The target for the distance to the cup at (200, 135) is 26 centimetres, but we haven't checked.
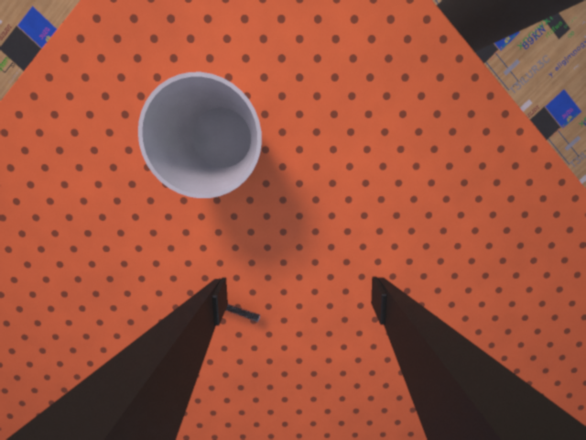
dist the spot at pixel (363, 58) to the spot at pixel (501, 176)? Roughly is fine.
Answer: That's roughly 19 centimetres.
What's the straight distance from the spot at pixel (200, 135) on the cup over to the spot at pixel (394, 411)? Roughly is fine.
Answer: Roughly 39 centimetres in a straight line.
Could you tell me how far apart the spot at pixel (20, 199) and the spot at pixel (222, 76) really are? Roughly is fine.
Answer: I'd say 24 centimetres.
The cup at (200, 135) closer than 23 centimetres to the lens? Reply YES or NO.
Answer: NO
